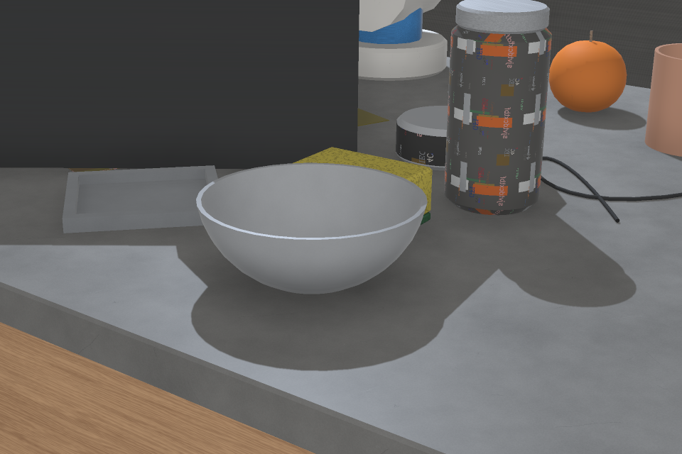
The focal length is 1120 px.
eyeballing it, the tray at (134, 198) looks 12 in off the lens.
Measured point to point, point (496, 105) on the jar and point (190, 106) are 10.1 in apart.
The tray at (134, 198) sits 32.9 in from the camera.
